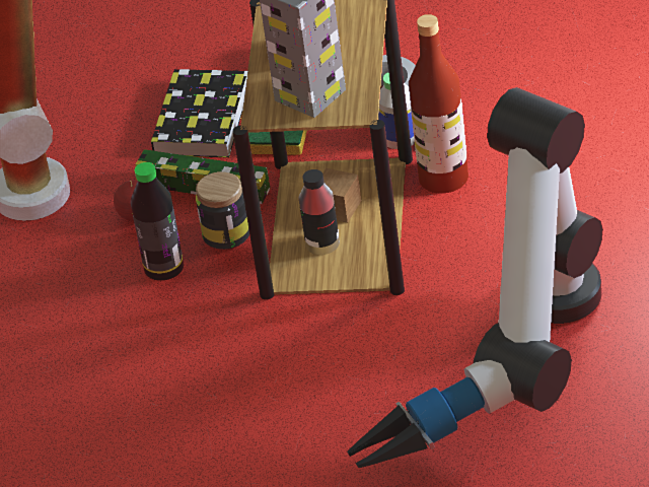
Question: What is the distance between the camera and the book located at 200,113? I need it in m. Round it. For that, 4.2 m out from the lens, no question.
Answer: 4.2 m

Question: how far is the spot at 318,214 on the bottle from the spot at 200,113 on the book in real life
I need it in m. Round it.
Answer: approximately 0.4 m

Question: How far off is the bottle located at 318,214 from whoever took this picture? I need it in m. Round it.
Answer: approximately 3.9 m

